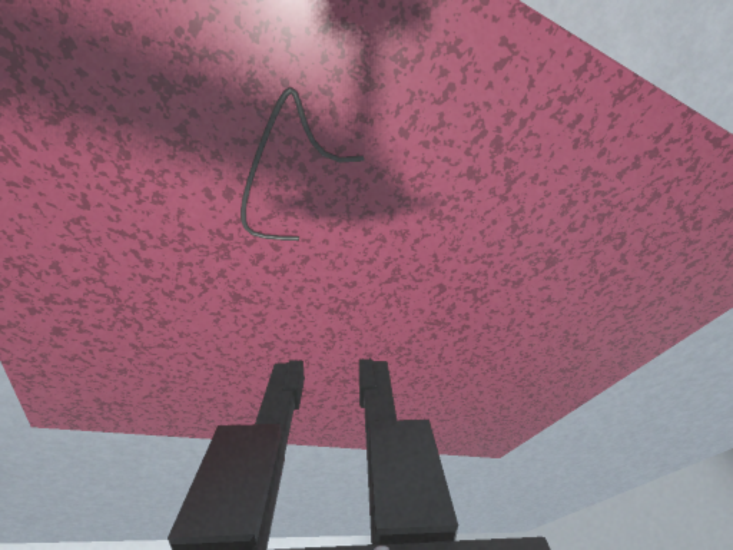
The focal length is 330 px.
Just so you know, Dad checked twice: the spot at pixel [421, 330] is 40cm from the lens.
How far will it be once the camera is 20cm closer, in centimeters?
20cm.

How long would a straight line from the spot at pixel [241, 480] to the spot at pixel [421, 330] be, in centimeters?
33.7cm.

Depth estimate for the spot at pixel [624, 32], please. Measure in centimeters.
62.6cm.

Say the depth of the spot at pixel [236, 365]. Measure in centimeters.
41.2cm.

